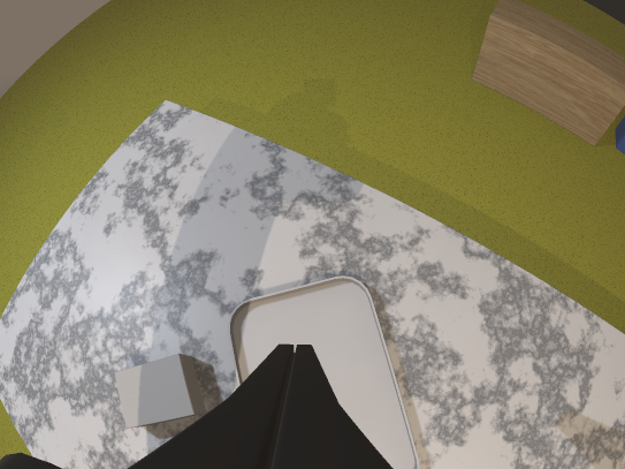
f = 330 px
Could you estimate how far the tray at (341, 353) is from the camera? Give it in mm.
354 millimetres
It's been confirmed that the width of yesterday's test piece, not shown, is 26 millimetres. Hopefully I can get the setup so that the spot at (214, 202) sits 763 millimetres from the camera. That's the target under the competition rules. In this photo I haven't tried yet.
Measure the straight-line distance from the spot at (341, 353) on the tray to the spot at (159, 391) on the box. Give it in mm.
218 millimetres
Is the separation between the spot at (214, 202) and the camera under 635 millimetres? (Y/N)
Y
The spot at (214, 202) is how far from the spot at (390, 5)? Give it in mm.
2215 millimetres
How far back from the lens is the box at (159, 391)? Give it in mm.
320 millimetres
